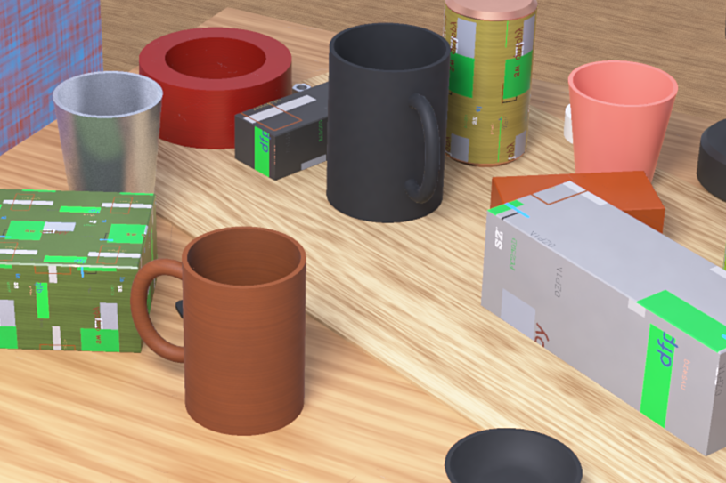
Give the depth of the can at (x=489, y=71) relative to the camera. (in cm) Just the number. 139.3
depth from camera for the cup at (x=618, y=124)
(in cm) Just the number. 135.7
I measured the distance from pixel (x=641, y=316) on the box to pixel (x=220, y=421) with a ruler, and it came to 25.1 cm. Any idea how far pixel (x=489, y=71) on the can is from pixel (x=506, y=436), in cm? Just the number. 36.4
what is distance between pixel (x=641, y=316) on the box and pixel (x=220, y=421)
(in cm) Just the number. 25.1
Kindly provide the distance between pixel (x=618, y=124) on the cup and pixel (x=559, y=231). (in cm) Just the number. 17.6
